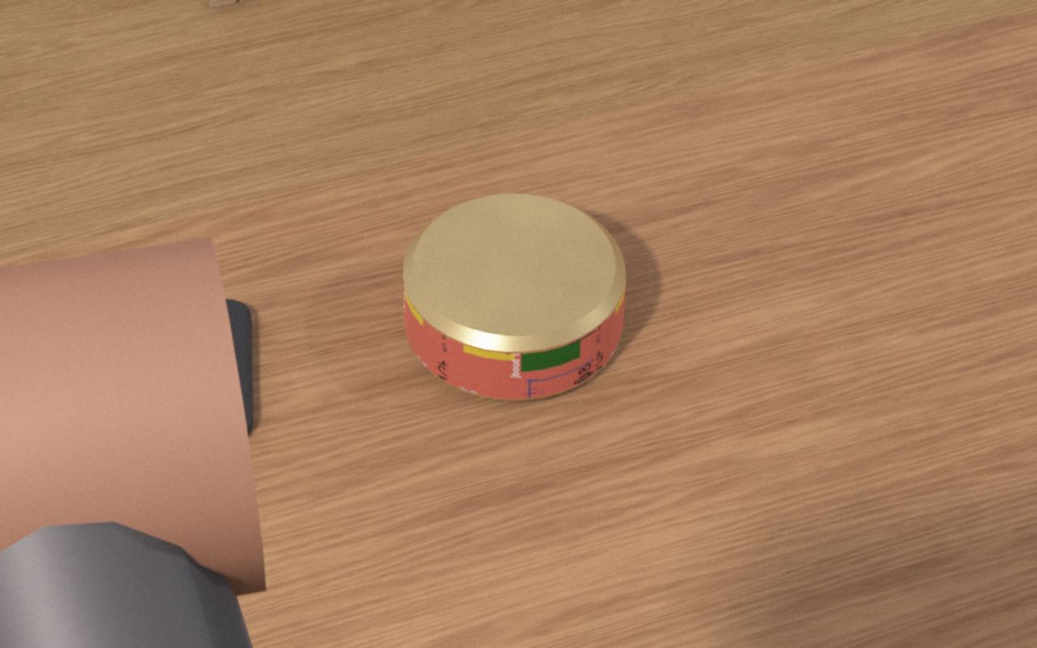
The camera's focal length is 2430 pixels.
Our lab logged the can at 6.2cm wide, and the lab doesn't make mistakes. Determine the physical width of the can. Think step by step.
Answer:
Physical size ≈ 6.2 cm (from the question)
So the width is 6.2 cm.
